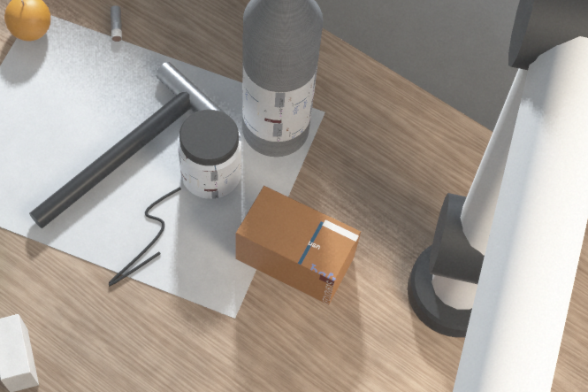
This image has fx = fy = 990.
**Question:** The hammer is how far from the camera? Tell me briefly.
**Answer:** Roughly 126.4 cm from the viewpoint.

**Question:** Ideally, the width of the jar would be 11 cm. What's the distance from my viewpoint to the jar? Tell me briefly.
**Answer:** Close to 117.3 cm.

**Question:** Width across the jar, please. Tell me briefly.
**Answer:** Looks like 7.4 cm.

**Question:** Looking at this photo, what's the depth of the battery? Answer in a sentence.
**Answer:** It's roughly 134.9 cm from the lens.

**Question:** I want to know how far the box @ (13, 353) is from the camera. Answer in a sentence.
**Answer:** It's 112.5 cm away.

